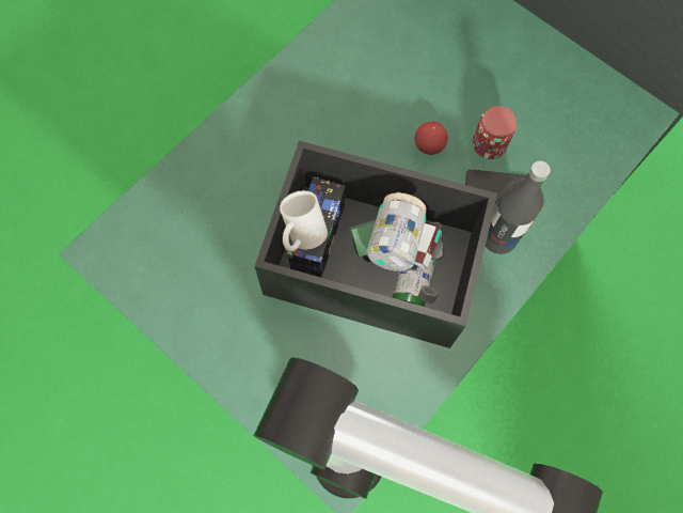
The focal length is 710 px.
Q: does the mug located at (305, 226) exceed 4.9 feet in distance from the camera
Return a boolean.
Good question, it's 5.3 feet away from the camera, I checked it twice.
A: True.
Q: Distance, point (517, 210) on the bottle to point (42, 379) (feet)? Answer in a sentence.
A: Going straight from point (517, 210) on the bottle to point (42, 379) covers 6.4 feet.
